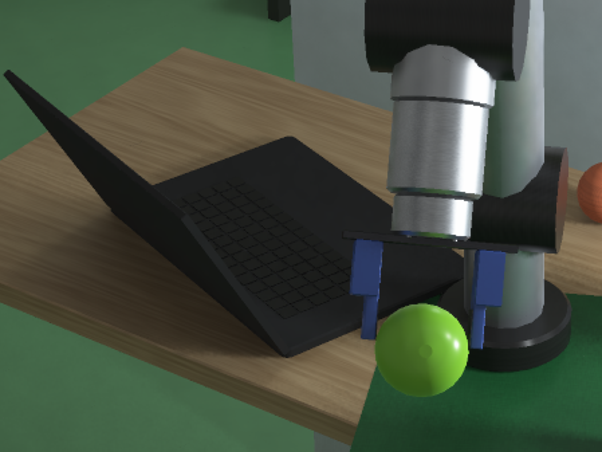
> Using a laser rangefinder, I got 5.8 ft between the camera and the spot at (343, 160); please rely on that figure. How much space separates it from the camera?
5.8 ft
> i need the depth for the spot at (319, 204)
5.6 ft
